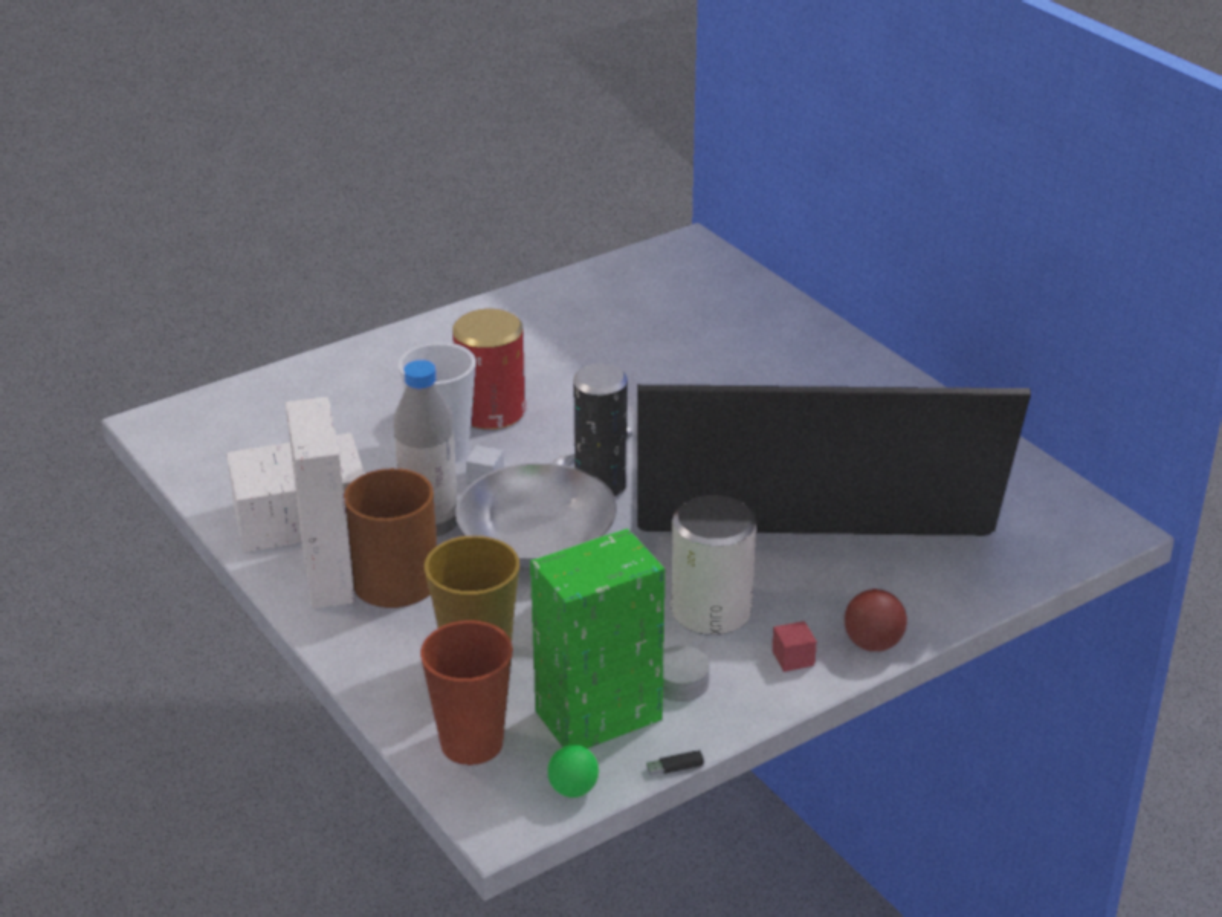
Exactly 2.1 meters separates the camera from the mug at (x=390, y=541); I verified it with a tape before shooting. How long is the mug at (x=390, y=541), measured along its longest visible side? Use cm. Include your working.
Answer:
Depth ≈ 210.0 cm (your figure)
Edges: (386, 468), (396, 607)
Size in pixels = √((396 - 386)² + (607 - 468)²) = 139 px
Focal length ≈ 1960 px
Real size = depth × size in pixels / focal length = 210.0 × 139 / 1960 = 14.9 cm
